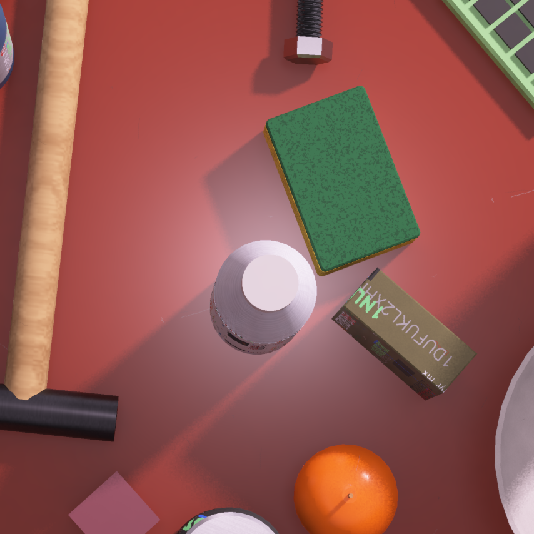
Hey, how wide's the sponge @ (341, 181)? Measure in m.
The sponge @ (341, 181) has a width of 0.06 meters.
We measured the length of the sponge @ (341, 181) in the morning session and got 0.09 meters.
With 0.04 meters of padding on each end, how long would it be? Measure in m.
That comes to 0.17 meters.
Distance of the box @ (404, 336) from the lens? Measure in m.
The camera sees the box @ (404, 336) at a depth of 1.29 meters.
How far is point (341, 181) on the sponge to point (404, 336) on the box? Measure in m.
Between point (341, 181) on the sponge and point (404, 336) on the box, the distance is 0.1 meters.
